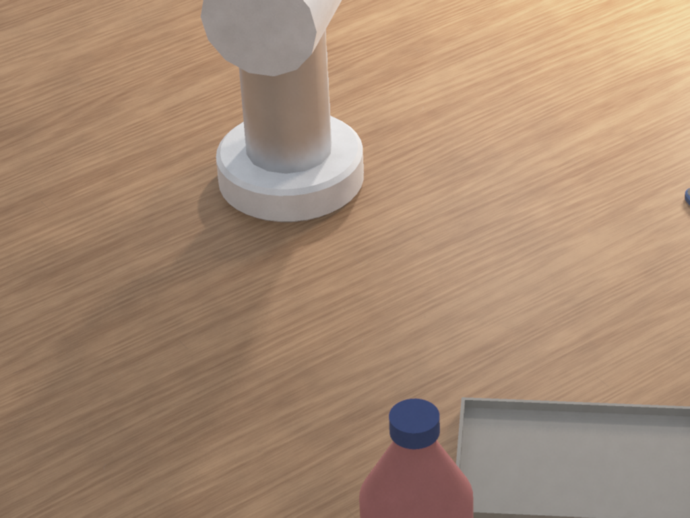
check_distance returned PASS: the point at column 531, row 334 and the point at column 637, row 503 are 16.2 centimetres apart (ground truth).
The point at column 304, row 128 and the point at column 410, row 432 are 44.2 centimetres apart.
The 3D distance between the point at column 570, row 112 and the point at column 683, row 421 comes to 33.9 centimetres.
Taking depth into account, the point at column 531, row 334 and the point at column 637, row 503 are 16.2 centimetres apart.
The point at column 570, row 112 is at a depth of 143.4 centimetres.
